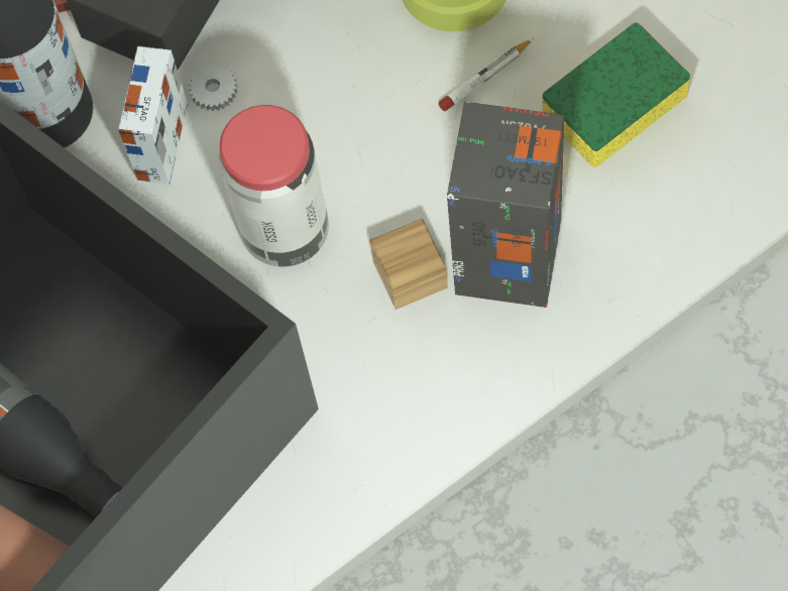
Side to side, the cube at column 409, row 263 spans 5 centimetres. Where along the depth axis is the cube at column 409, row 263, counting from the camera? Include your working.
Actual size ≈ 5.0 cm, as given
Opposite edges: (380, 275), (438, 251)
Apparent size = √((438 − 380)² + (275 − 251)²) = 63 px
Focal length ≈ 2130 px
Depth = focal length × actual size ÷ apparent size = 2130 × 5.0 ÷ 63 = 169.0 cm
